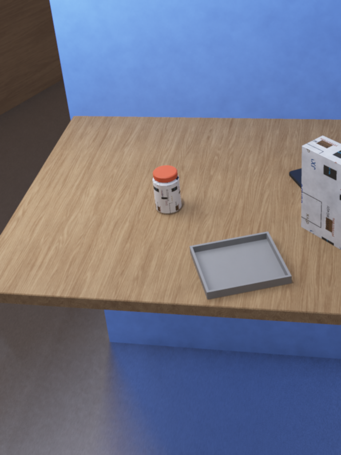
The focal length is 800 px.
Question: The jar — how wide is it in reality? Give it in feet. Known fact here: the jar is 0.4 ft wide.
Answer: 0.4 ft

